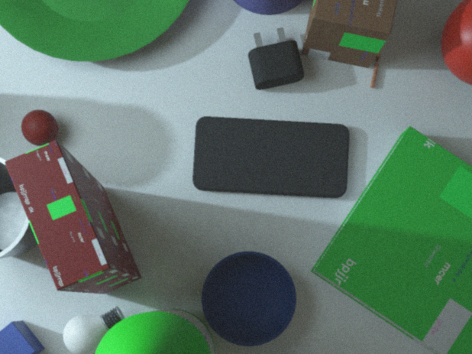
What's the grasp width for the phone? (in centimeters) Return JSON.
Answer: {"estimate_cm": 6.9}
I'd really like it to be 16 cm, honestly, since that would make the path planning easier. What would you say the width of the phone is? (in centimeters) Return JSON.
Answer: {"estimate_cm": 6.9}
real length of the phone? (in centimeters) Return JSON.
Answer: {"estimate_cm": 14.1}
